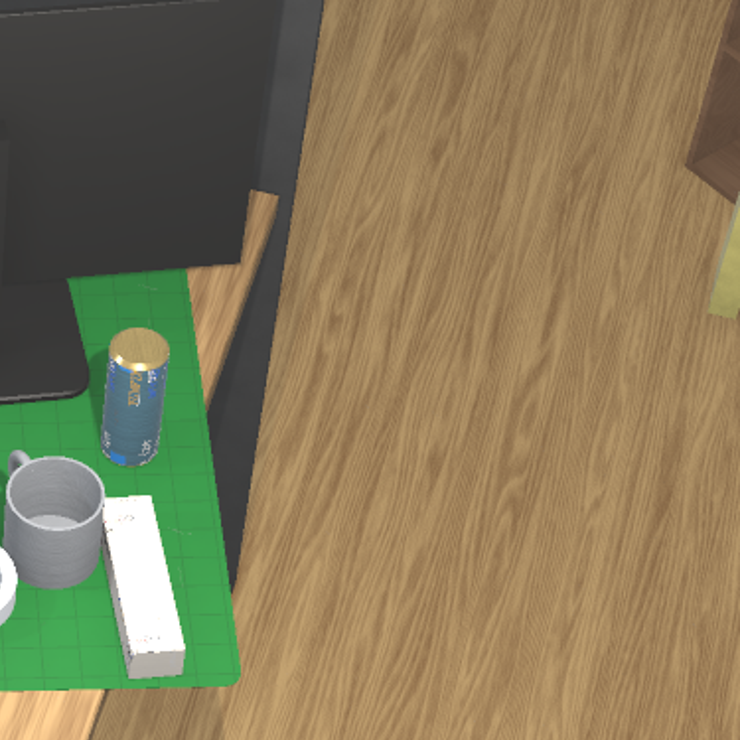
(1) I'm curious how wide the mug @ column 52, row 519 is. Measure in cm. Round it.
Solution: 8 cm
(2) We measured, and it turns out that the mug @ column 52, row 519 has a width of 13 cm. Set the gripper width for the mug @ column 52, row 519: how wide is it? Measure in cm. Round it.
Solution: 13 cm
